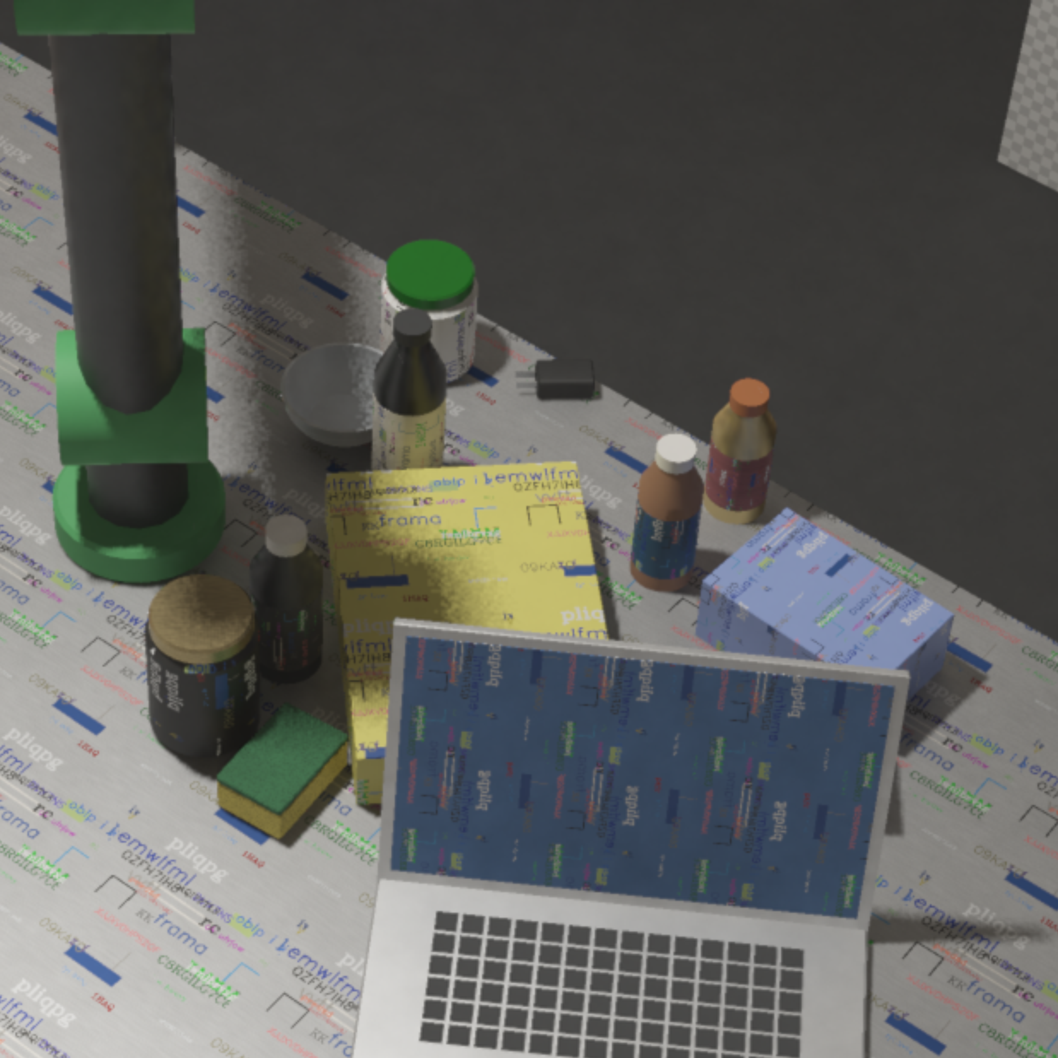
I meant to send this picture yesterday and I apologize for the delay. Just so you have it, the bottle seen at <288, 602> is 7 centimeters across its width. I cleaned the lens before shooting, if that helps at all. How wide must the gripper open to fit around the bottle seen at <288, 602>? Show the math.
Actual span ≈ 7.0 cm (as stated)
There's nothing to calculate: the width is 7.0 cm.
